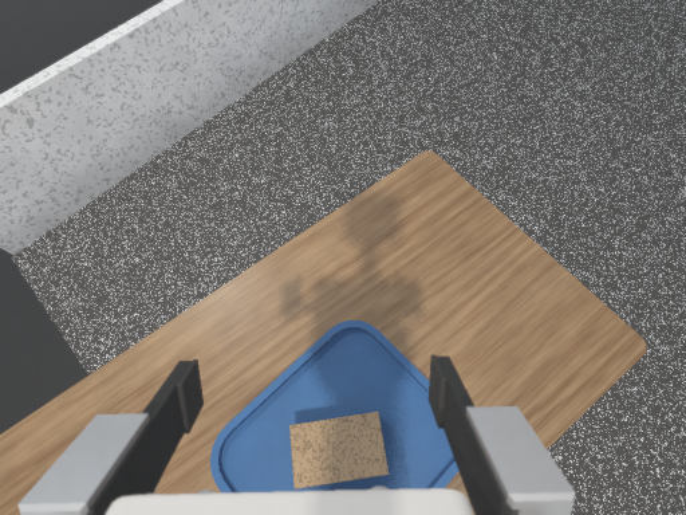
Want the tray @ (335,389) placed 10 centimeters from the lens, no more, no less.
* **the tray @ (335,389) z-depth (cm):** 42
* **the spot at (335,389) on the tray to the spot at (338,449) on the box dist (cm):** 7
